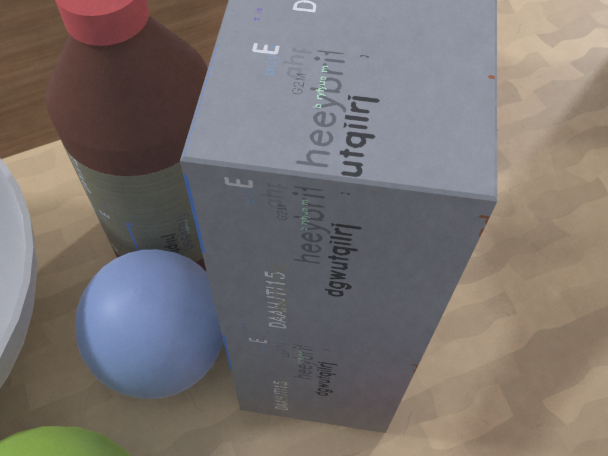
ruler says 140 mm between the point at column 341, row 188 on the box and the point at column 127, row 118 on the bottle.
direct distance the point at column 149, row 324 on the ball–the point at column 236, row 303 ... 82 mm
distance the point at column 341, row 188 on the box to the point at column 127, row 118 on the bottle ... 140 mm
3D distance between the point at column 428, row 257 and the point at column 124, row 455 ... 173 mm
